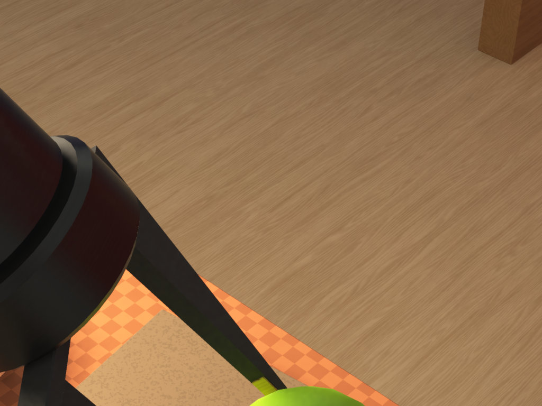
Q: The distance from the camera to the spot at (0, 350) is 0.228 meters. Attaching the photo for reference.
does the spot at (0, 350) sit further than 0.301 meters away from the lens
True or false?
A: false
